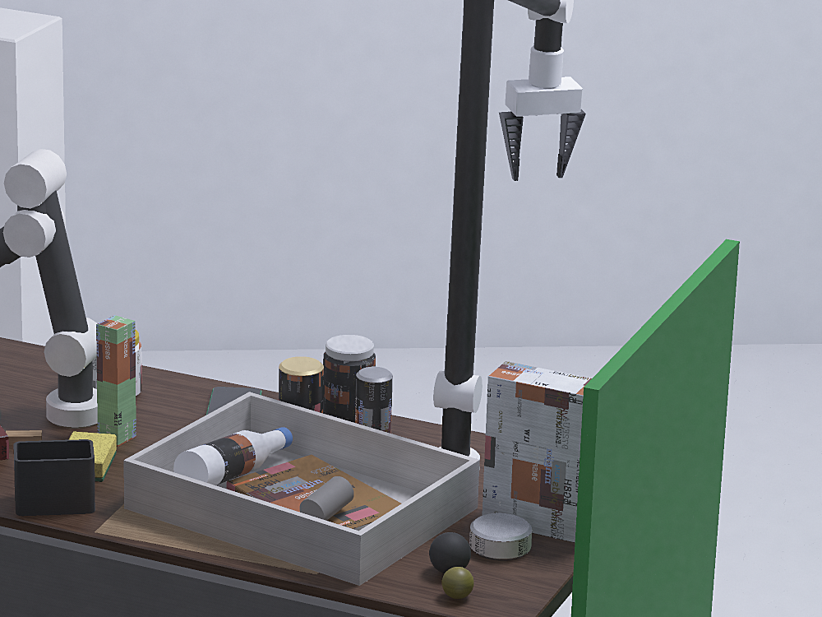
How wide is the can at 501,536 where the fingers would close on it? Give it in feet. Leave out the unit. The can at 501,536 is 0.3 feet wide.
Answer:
0.3
